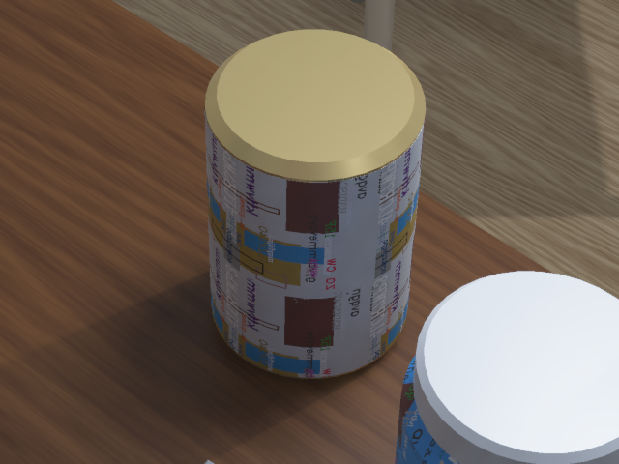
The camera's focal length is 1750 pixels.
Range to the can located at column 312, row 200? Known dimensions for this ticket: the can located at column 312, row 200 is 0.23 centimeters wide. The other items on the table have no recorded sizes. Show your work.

0.23 centimeters can't be right, so I'll go by the picture.
Physical size: about 7.2 cm
Endpoints: (208, 203), (417, 203)
Apparent size = 417 - 208 = 209 px
Distance from the camera = focal length * physical size / apparent size = 1750 * 7.2 / 209 = 60.3 cm
